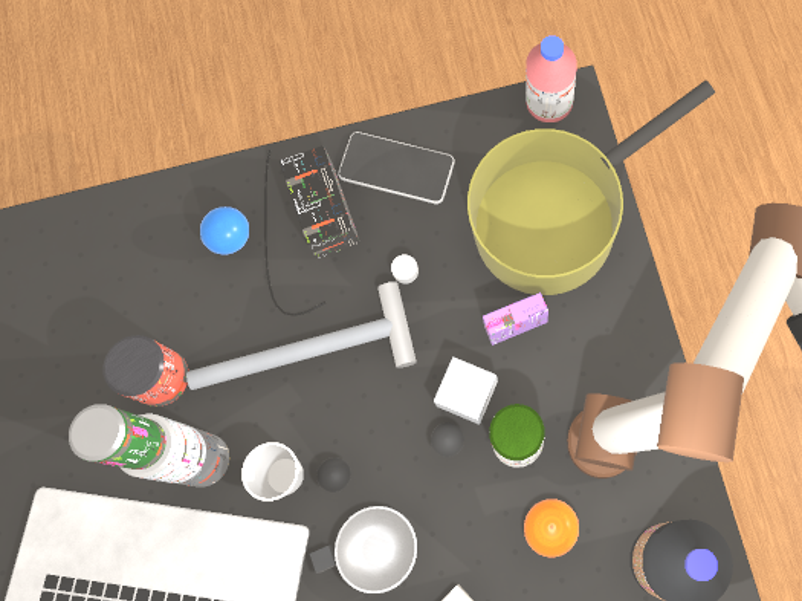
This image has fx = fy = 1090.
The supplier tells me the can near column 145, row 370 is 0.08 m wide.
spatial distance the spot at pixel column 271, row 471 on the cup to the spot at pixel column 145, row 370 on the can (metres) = 0.24
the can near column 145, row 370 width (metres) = 0.08
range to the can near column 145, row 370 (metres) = 1.53
